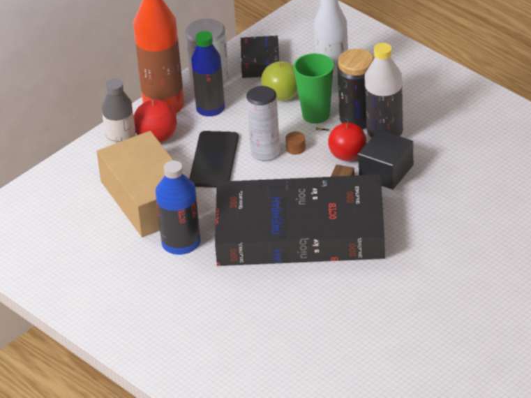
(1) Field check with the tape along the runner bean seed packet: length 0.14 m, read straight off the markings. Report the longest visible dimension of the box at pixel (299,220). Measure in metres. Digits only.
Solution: 0.28
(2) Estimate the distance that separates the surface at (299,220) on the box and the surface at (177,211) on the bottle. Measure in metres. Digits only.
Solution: 0.21
